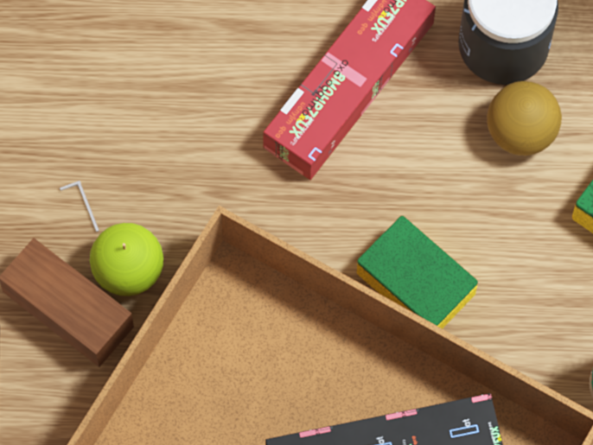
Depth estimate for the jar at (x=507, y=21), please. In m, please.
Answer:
2.38
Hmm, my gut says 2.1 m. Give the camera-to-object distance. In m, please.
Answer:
2.38
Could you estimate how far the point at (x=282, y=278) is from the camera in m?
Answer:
2.41
